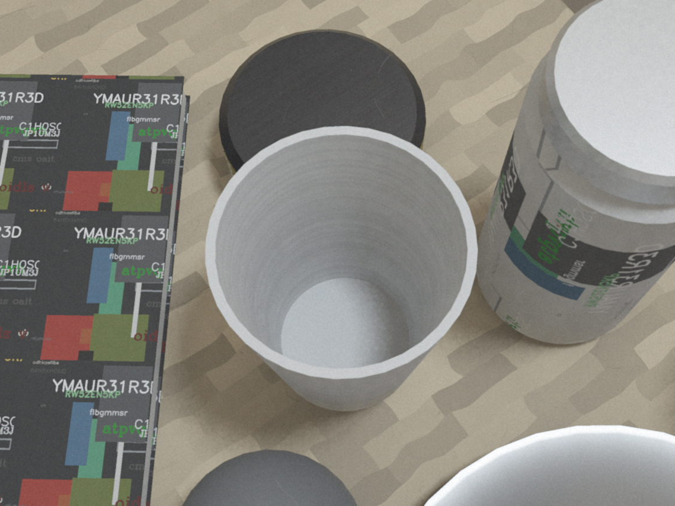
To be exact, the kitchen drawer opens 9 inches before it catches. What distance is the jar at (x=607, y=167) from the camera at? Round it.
Around 9 inches
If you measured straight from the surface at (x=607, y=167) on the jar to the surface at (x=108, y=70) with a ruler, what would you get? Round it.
Around 10 inches
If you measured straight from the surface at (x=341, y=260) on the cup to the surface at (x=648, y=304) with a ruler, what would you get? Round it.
Around 5 inches
